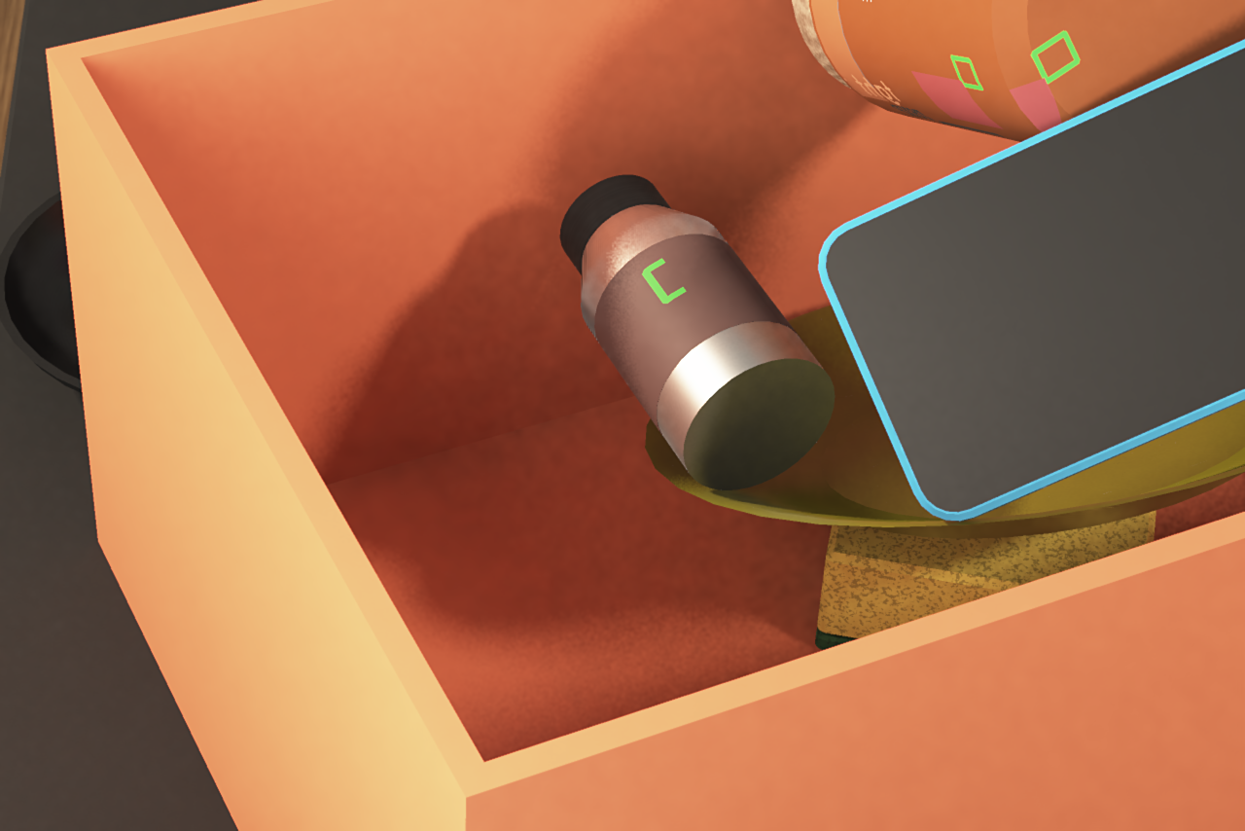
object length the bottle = 94 millimetres
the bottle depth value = 732 millimetres
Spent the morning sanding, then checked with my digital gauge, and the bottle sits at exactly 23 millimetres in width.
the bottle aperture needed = 23 millimetres
